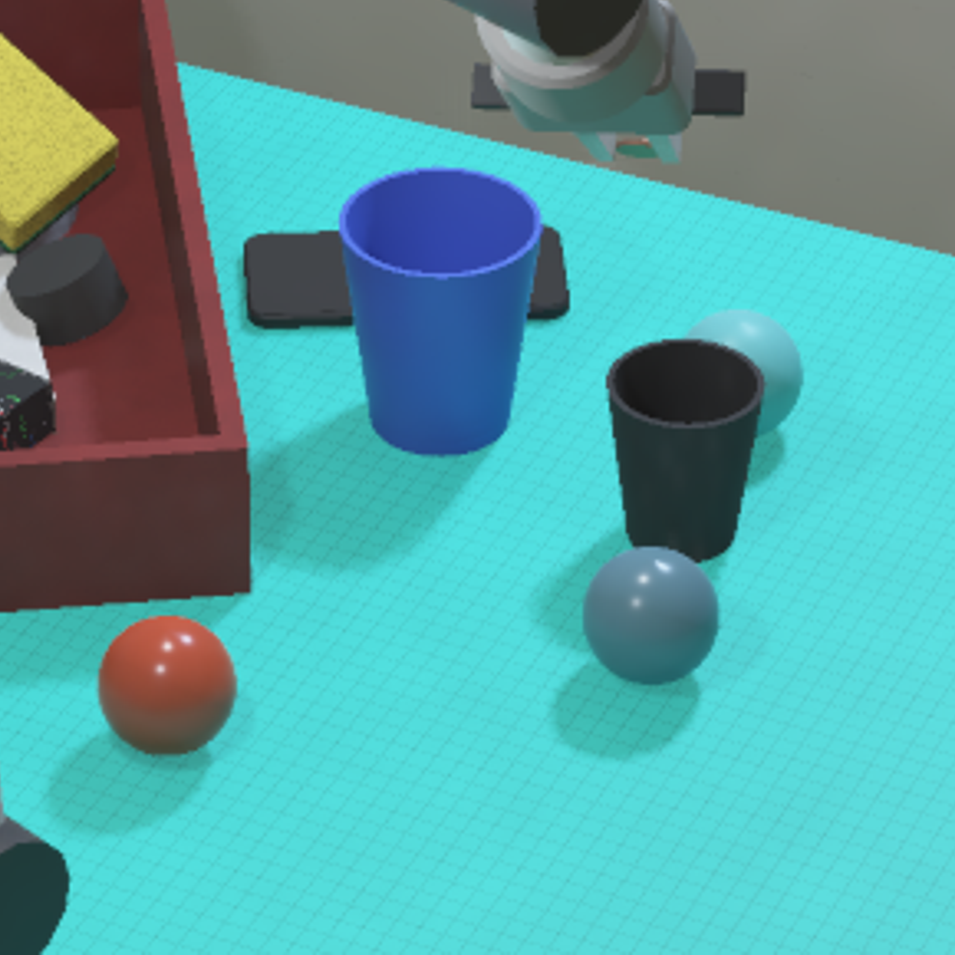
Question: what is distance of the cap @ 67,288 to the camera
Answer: The depth of the cap @ 67,288 is 2.6 metres.

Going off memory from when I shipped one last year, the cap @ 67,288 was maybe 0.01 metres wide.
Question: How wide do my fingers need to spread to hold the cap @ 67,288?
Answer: The physical width of the cap @ 67,288 comes out to 0.05 metres.

